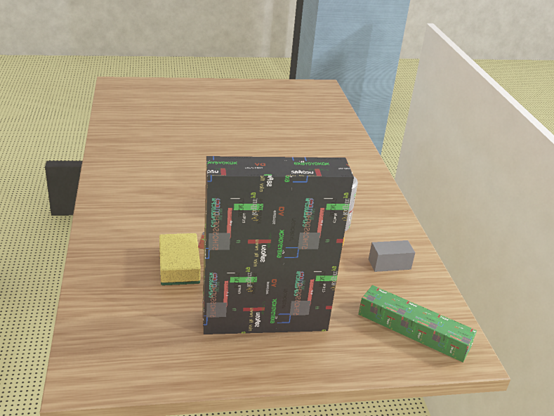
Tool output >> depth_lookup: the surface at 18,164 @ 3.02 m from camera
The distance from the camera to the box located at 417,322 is 1.07 m.
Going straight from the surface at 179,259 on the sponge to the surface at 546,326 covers 0.79 m.
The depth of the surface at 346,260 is 1.26 m.
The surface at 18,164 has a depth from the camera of 3.02 m.
